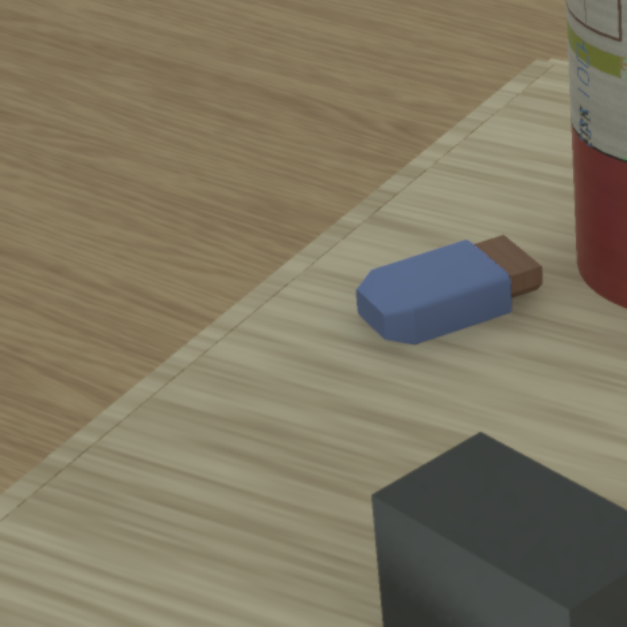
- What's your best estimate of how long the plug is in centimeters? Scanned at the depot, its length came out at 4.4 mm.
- I think there's been a mix-up: it looks like 4.4 centimeters, not 4.4 mm.
